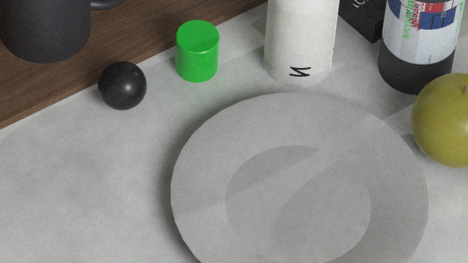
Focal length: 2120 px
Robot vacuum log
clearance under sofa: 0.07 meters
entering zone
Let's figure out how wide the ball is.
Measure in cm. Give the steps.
Depth ≈ 169.0 cm
Endpoints: (97, 85), (146, 85)
Apparent size = 146 - 97 = 49 px
Real size = depth · apparent size / focal length = 169.0 · 49 / 2120 = 3.9 cm
